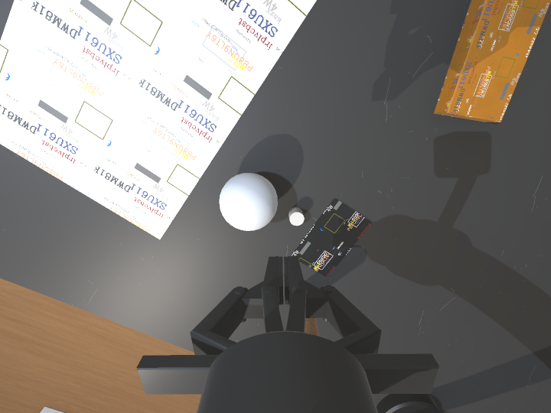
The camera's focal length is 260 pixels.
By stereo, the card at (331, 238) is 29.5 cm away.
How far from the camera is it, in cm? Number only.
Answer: 29.5
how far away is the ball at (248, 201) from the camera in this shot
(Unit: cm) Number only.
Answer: 22.3
